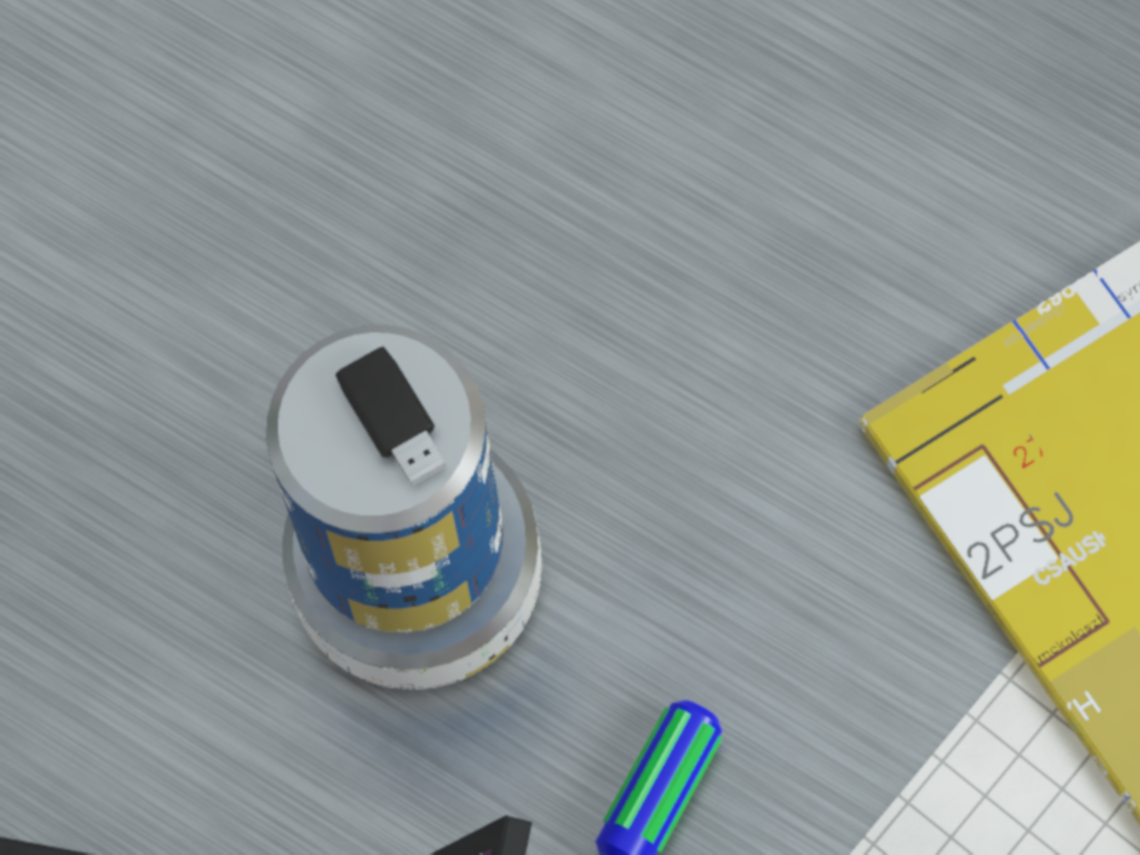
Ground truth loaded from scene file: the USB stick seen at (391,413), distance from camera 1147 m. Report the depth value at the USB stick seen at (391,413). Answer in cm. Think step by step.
1147 m can't be right, so I'll go by the picture.
True size ≈ 1.8 cm
Edges: (367, 433), (419, 401)
Size in pixels = √((419 − 367)² + (433 − 401)²) = 61 px
Focal length ≈ 3840 px
Distance from the camera = focal length × true size / size in pixels = 3840 × 1.8 / 61 = 113.3 cm
